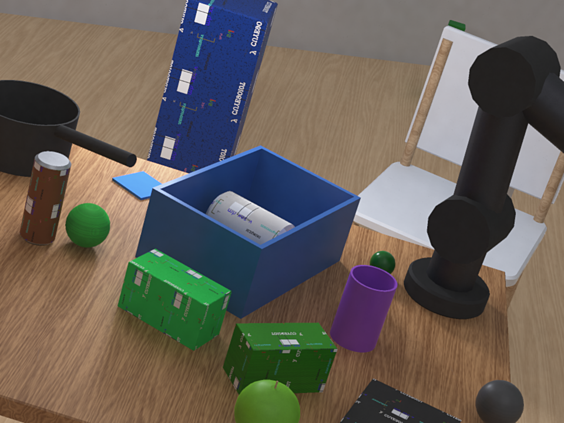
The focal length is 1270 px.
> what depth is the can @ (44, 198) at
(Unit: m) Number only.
1.8
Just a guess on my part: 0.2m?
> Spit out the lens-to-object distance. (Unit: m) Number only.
1.8
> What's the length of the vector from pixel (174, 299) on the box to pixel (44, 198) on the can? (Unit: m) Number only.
0.3
